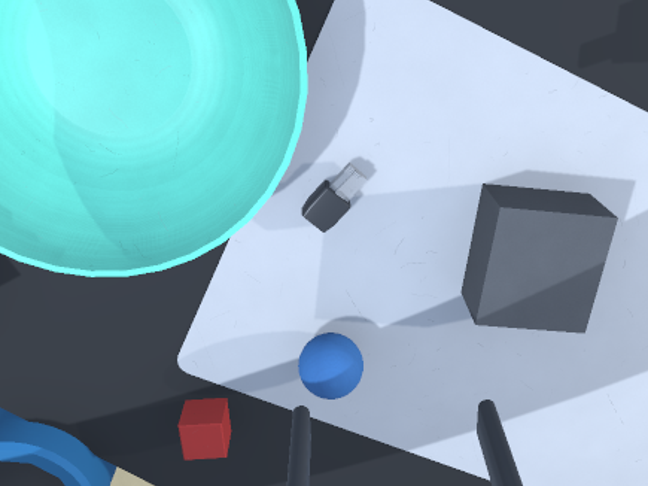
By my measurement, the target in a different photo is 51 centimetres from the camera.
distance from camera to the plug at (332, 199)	32.2 centimetres
